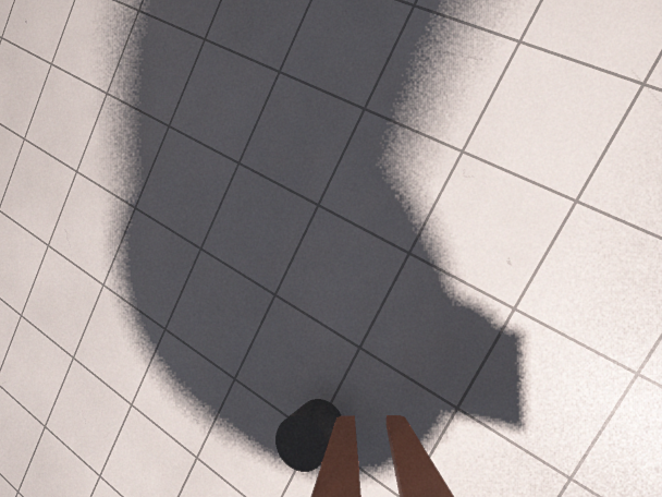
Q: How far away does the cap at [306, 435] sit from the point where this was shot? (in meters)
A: Roughly 0.135 m.
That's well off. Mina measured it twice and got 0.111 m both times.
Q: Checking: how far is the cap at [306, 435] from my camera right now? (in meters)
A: The answer is 0.111 m.
